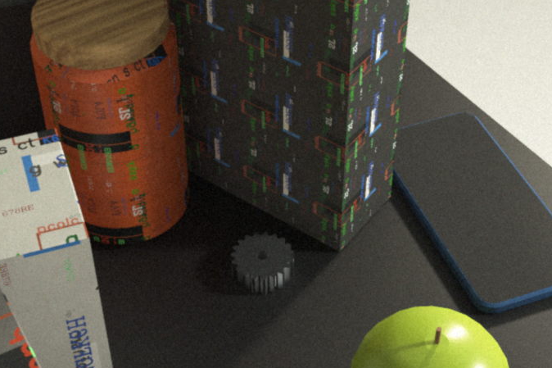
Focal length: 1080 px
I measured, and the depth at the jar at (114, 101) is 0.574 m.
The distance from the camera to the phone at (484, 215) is 0.666 m.
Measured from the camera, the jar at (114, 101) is 0.574 m away.
